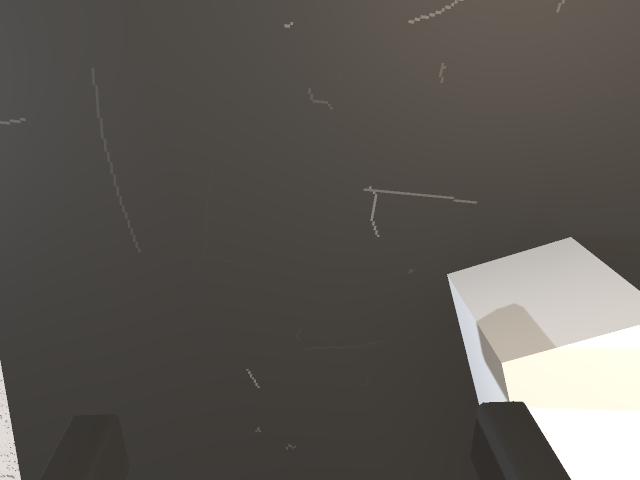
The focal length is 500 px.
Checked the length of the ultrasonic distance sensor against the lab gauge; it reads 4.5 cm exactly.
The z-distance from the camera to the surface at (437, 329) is 16.1 cm.
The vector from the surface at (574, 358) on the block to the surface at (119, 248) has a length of 12.1 cm.
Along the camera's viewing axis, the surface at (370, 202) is 14.1 cm out.
